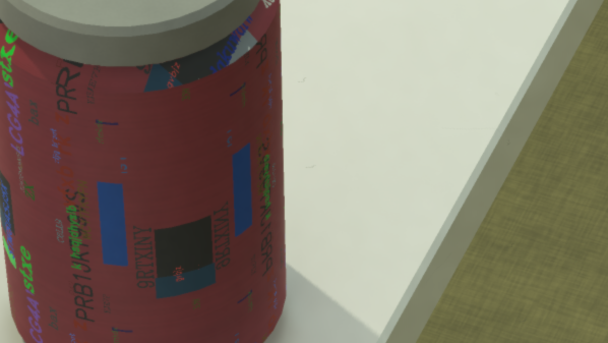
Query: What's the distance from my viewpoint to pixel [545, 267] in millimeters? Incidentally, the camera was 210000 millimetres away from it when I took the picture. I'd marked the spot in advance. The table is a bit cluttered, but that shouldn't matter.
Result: I think there's been a mix-up: it looks like 1909 millimetres, not 210000 millimetres.
